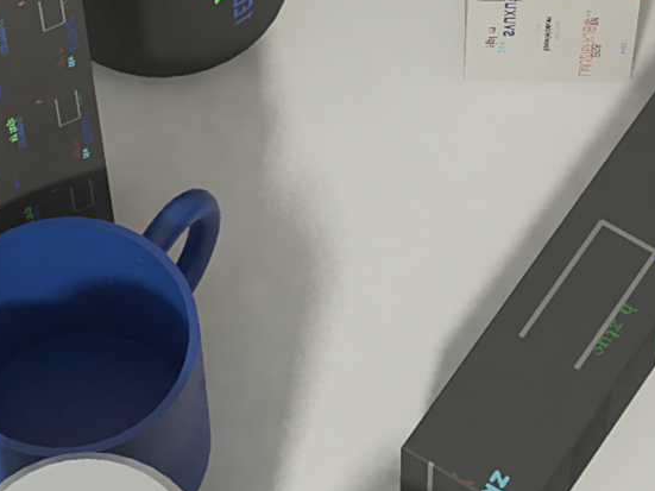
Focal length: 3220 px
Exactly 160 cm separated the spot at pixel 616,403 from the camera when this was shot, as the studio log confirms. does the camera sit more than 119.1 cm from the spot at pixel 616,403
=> Yes.
